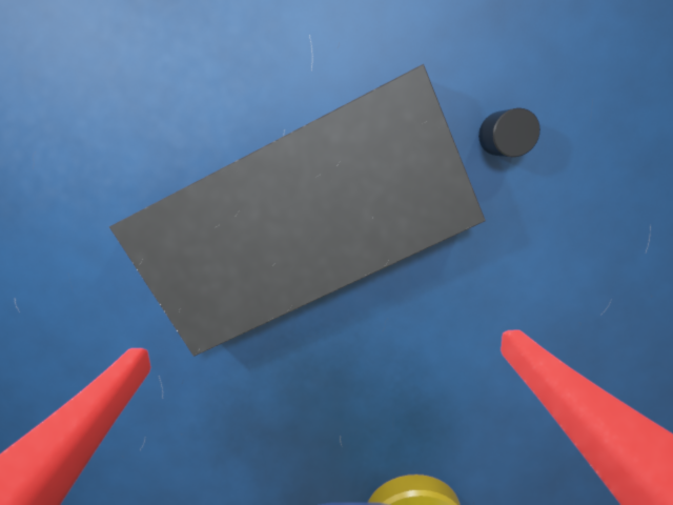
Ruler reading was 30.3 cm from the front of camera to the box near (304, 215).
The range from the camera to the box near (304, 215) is 30.3 cm.
